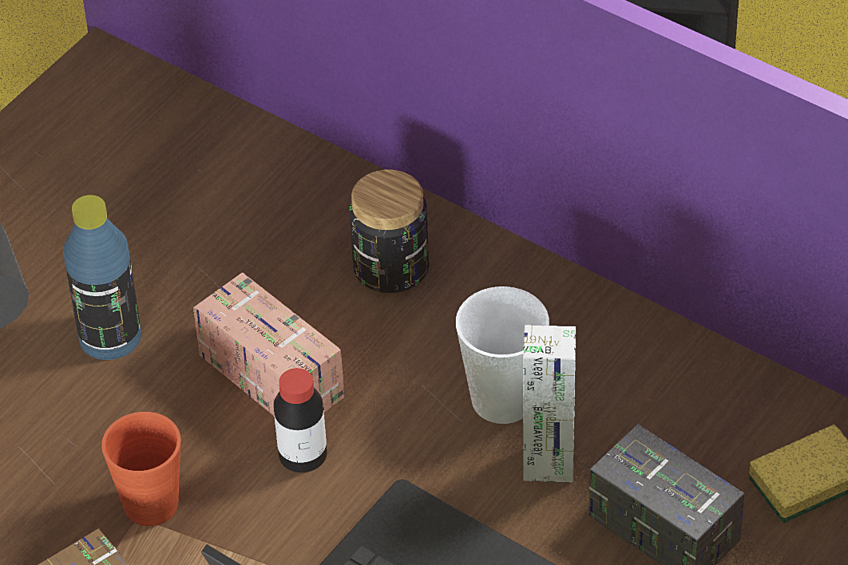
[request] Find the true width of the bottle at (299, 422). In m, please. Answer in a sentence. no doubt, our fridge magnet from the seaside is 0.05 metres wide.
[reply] I'd put it at 0.04 metres.
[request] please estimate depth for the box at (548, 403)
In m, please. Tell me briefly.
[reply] Somewhere near 2.46 metres.
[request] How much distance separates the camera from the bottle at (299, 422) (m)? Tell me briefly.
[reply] Maybe 2.5 metres.
